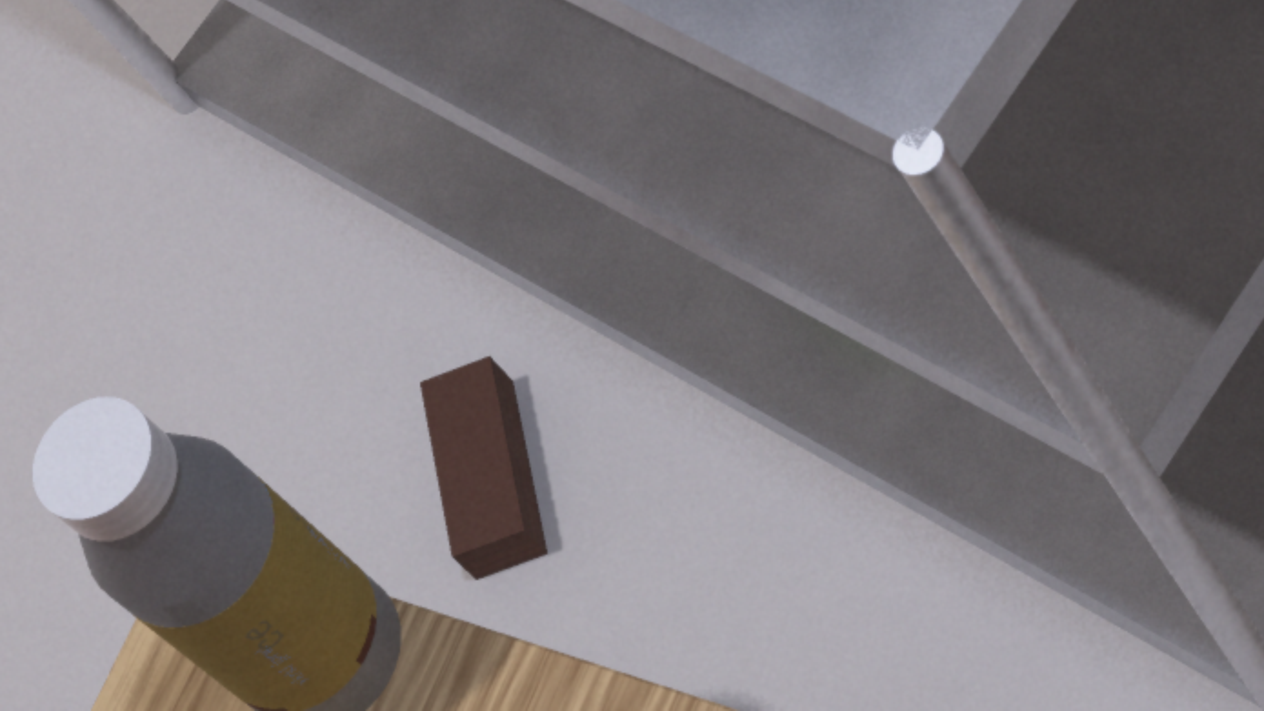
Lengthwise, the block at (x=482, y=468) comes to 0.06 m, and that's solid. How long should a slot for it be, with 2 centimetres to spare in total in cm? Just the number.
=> 8
